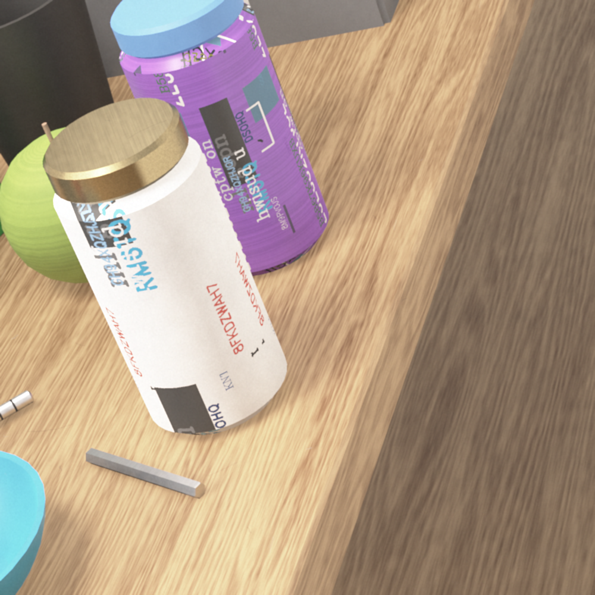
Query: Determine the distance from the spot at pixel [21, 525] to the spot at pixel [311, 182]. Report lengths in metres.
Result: 0.224 m
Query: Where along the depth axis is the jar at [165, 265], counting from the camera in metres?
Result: 0.753 m
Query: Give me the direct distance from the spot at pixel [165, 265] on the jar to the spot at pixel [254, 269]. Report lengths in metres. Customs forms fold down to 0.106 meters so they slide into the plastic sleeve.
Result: 0.141 m
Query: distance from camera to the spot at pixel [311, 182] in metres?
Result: 0.893 m
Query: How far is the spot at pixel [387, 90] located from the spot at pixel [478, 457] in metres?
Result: 0.985 m
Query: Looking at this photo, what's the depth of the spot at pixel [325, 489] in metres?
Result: 0.75 m
